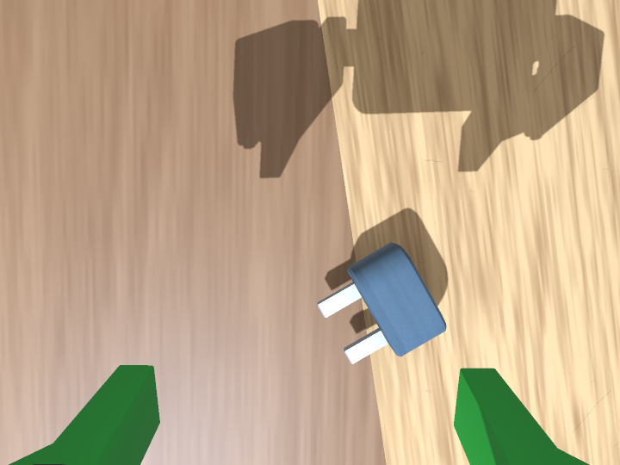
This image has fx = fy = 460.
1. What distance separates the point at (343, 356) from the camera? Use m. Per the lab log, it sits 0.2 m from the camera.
0.2 m
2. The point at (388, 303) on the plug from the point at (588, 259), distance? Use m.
0.099 m
